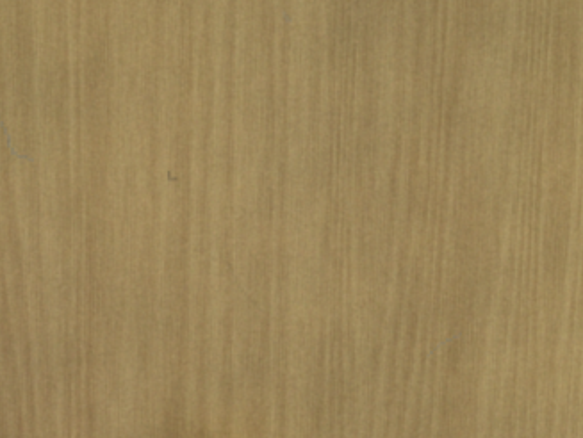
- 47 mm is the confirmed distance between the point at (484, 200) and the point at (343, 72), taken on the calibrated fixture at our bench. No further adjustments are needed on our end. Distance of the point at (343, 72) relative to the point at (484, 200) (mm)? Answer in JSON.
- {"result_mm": 47}
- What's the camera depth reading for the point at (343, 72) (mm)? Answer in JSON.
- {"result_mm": 186}
